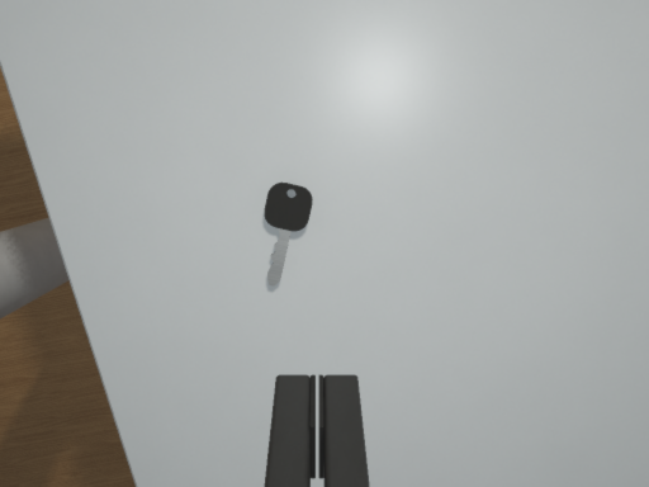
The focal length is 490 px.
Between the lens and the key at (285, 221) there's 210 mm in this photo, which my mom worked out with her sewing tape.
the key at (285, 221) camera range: 210 mm
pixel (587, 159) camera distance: 208 mm
